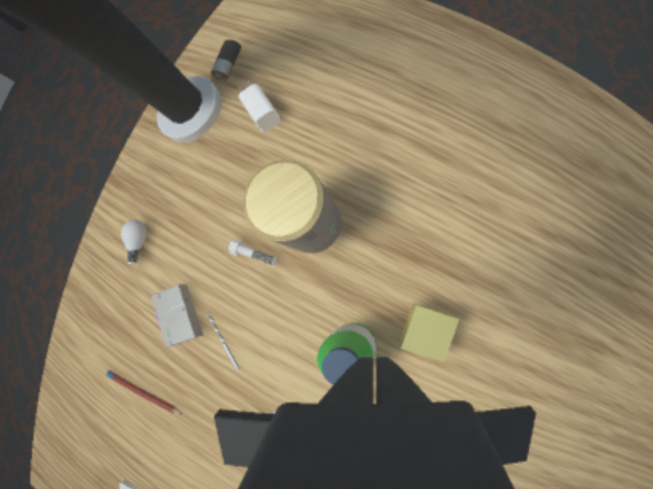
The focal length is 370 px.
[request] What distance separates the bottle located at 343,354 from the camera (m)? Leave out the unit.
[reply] 0.275
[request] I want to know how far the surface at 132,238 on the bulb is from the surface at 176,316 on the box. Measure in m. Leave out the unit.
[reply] 0.109
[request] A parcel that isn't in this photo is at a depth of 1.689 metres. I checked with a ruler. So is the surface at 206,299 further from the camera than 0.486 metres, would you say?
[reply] Nope
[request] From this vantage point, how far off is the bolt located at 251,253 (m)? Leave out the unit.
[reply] 0.396
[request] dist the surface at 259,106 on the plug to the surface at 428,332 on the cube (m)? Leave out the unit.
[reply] 0.298
